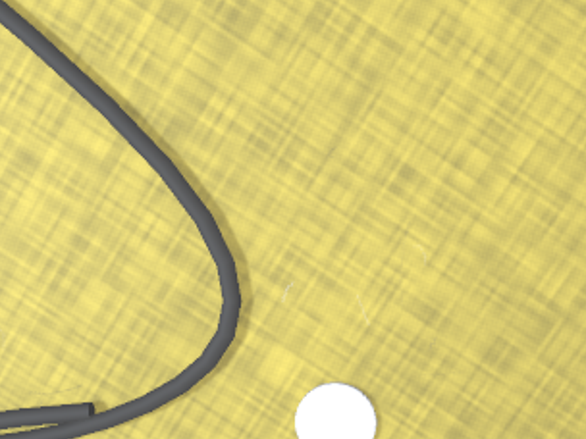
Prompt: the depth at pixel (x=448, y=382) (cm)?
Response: 30.1

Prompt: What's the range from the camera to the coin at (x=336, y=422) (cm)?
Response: 30.5

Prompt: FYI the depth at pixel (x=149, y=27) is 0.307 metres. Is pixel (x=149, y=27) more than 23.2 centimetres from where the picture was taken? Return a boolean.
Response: true

